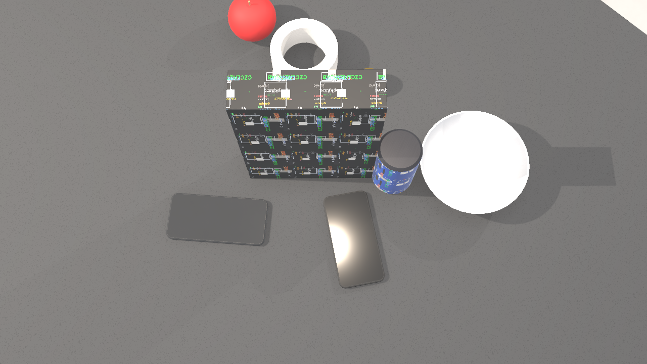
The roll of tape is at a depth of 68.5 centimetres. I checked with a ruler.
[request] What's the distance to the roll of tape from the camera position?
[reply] 68.5 centimetres
